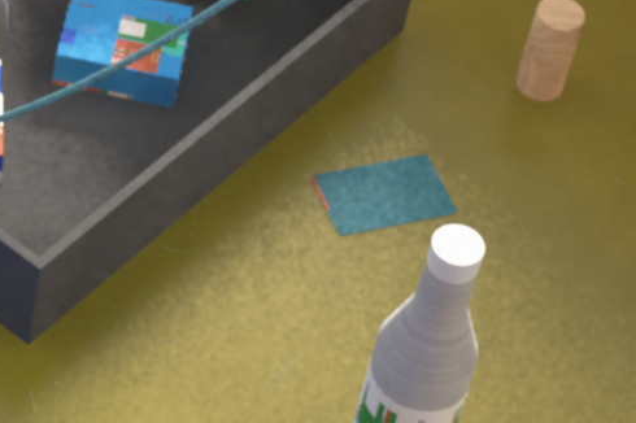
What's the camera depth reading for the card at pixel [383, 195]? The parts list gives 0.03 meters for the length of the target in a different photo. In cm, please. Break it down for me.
Real span ≈ 8.4 cm
Edge pixels: (324, 206), (442, 183)
Apparent span = √((442 - 324)² + (206 - 183)²) = 120 px
Focal length ≈ 3290 px
Distance = focal length · real span / apparent span = 3290 · 8.4 / 120 = 230.3 cm
